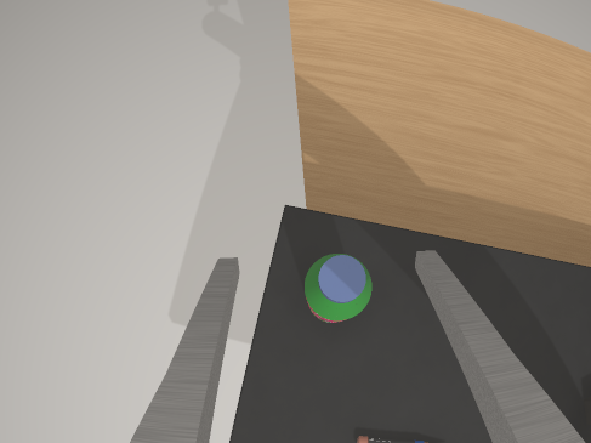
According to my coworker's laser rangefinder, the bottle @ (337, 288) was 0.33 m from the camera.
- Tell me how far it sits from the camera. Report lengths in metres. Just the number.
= 0.33
